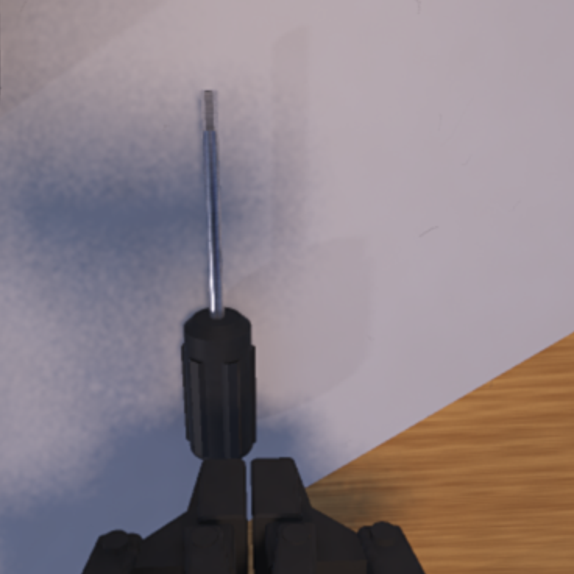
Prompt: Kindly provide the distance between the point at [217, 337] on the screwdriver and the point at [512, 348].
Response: approx. 0.095 m

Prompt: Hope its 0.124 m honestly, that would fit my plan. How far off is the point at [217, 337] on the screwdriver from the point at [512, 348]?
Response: approx. 0.095 m

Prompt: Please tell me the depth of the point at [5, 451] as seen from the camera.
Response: approx. 0.217 m

